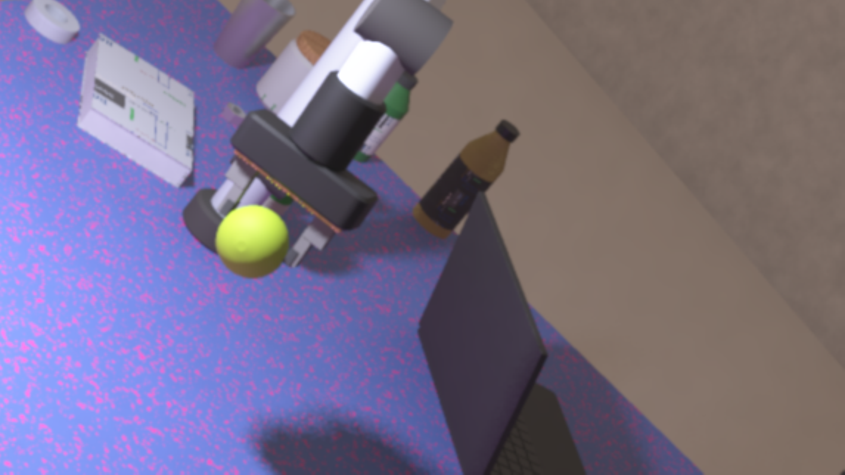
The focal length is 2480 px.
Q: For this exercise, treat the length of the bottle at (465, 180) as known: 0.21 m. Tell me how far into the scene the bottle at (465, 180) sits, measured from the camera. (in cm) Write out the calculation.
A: True size ≈ 21.0 cm (from the question)
Edges: (424, 229), (512, 125)
Size in pixels = √((512 - 424)² + (229 - 125)²) = 136 px
Depth = focal length · true size / size in pixels = 2480 · 21.0 / 136 = 382.9 cm
